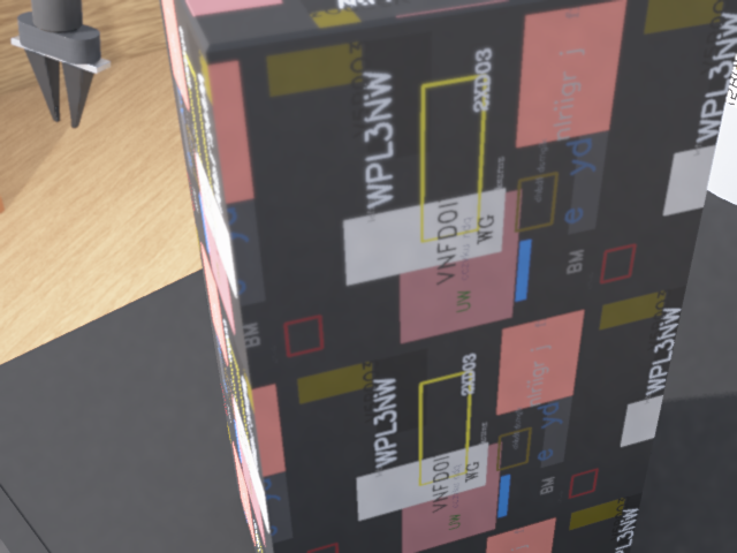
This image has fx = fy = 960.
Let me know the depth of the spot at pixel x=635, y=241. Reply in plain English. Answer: It's roughly 186mm from the lens.
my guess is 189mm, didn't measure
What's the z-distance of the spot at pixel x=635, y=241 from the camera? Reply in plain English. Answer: Estimated at 186mm.
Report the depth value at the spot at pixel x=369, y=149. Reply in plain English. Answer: It's about 155mm away.
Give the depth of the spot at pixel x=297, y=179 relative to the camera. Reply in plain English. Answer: 154mm.
